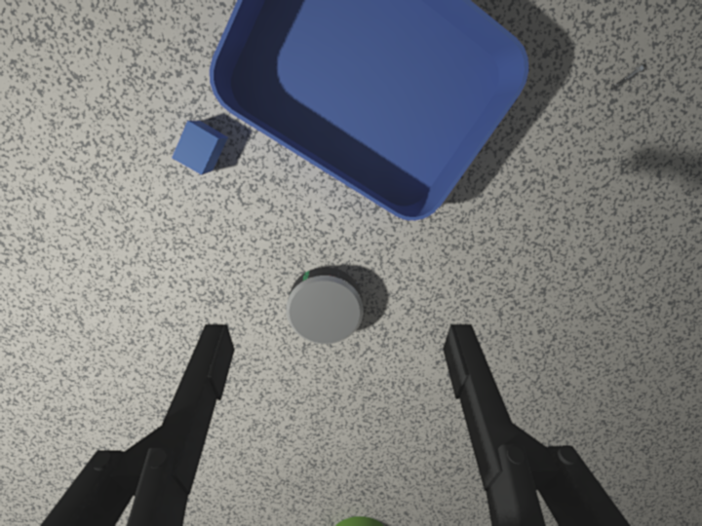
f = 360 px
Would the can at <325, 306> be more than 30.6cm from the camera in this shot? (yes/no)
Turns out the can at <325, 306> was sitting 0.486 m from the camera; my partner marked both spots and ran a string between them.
yes

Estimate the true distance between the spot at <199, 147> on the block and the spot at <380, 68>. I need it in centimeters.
Taking depth into account, the spot at <199, 147> on the block and the spot at <380, 68> are 22.9cm apart.

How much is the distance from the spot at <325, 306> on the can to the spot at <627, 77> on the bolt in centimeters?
Going straight from the spot at <325, 306> on the can to the spot at <627, 77> on the bolt covers 46.2cm.

